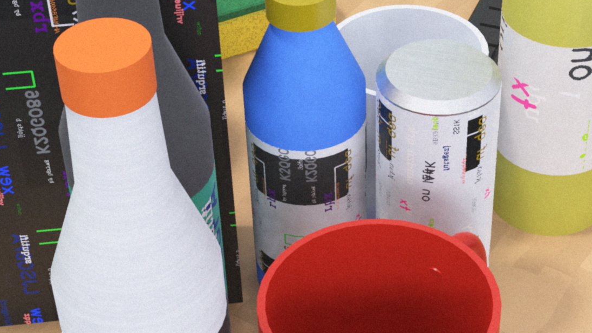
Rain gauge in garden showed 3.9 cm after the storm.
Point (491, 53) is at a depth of 77.7 cm.
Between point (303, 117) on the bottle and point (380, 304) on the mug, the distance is 8.6 cm.
